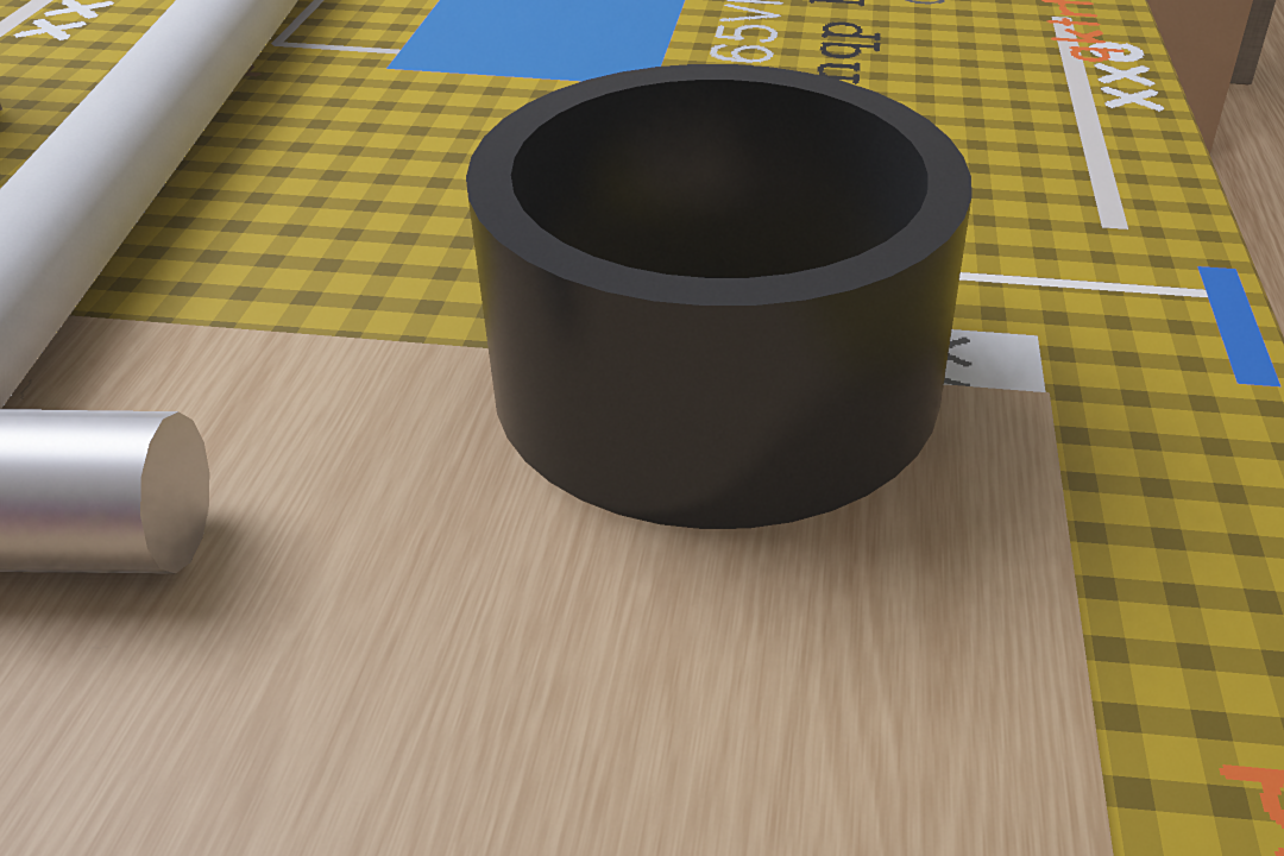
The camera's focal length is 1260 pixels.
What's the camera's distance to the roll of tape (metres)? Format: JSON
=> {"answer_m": 0.202}
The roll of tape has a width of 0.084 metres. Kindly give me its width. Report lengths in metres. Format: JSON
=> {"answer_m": 0.084}
